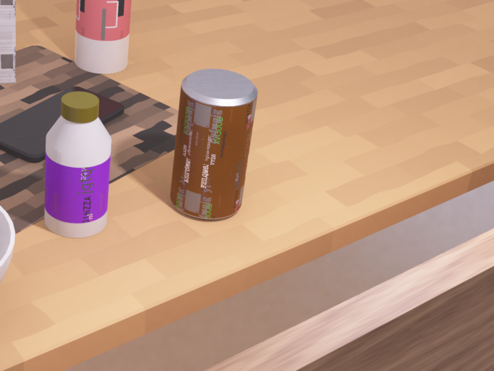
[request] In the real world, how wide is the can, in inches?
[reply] 2.5 in
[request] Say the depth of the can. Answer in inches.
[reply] 32.2 in
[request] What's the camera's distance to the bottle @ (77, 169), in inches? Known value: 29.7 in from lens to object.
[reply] 29.7 in
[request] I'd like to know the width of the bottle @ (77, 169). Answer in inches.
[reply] 2 in
